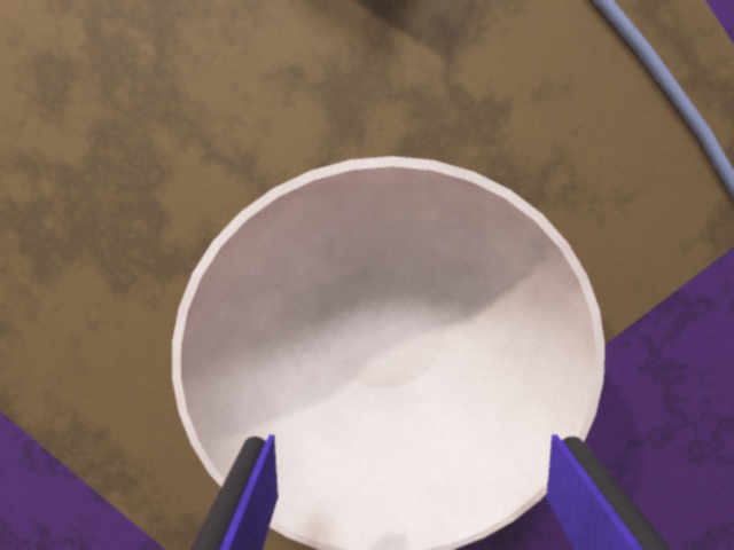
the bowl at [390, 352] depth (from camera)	0.209m
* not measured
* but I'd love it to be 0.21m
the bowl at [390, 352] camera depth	0.209m
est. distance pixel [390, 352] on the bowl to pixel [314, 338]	0.037m
